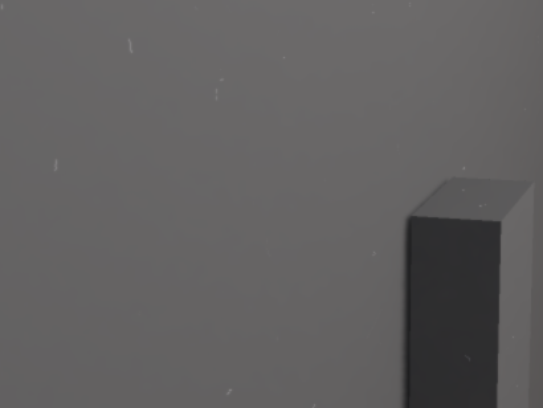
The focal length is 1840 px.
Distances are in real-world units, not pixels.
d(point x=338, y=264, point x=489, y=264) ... 8 cm
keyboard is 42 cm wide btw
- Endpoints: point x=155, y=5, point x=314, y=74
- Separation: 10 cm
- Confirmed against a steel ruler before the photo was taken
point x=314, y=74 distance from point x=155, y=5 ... 10 cm
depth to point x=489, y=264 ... 50 cm
